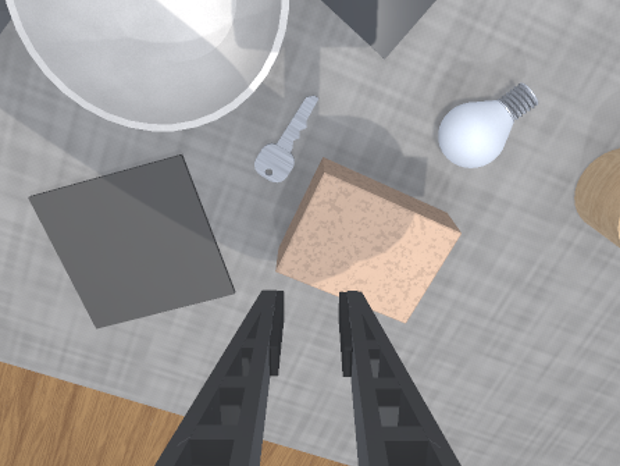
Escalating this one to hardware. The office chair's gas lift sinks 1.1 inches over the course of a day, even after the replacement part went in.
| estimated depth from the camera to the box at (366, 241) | 9.4 inches |
